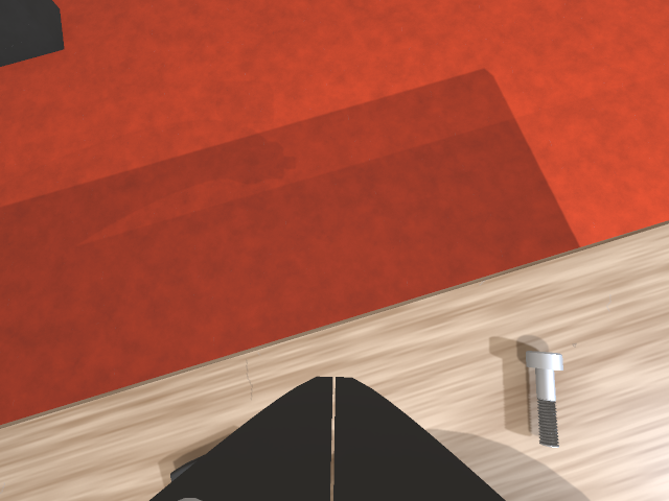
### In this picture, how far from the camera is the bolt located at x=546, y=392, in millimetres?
161

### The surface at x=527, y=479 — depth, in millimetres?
162

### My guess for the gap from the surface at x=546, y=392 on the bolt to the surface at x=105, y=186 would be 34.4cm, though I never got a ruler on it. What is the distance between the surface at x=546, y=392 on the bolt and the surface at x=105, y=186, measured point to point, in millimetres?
1256

